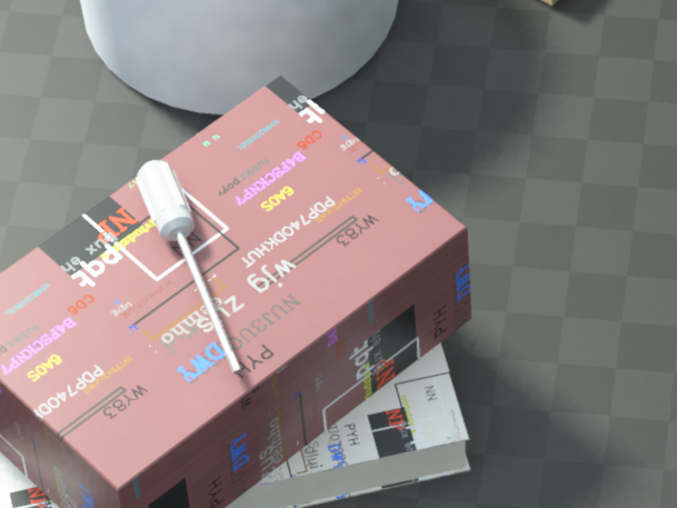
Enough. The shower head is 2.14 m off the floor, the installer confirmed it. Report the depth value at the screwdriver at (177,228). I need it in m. 1.66 m.
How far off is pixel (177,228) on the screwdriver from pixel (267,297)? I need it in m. ~0.05 m
